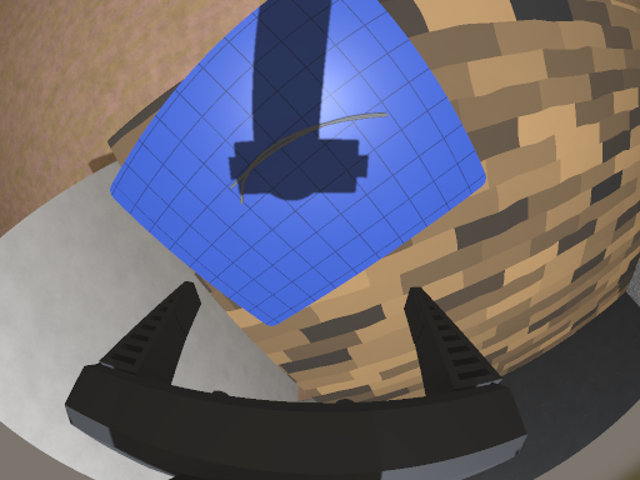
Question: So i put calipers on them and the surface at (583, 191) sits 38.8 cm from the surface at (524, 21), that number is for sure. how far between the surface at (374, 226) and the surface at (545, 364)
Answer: 99.6 cm

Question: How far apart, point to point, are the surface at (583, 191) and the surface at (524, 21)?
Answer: 38.8 cm, going by the figure you gave.

